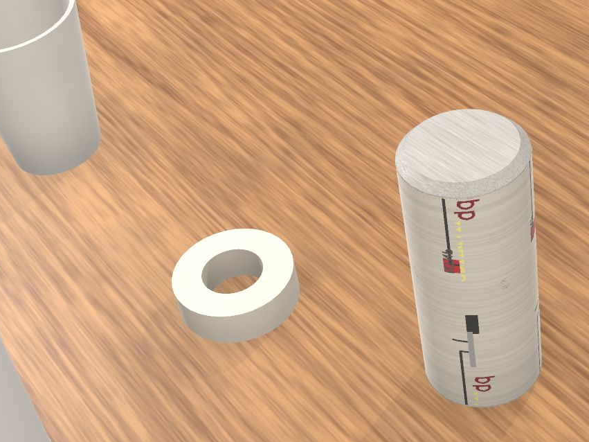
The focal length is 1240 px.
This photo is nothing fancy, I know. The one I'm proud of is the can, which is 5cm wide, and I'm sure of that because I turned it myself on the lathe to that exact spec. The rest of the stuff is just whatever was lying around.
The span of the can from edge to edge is 5cm.
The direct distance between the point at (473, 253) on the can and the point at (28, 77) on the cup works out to 30cm.
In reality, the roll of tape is 6cm wide.
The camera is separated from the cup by 67cm.
